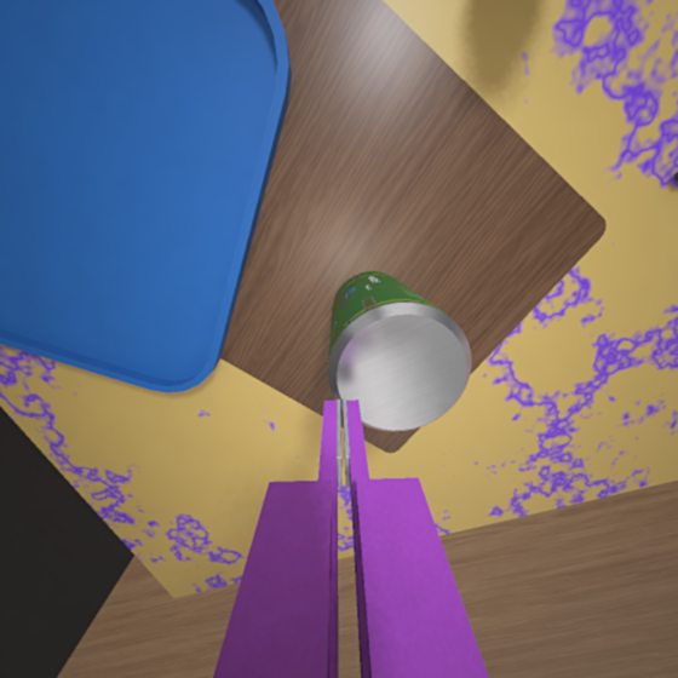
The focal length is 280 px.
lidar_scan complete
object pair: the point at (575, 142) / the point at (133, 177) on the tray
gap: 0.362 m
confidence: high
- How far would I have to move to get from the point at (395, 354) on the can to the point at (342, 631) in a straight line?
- 2.691 m
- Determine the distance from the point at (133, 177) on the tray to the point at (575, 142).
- Straight line: 0.362 m.
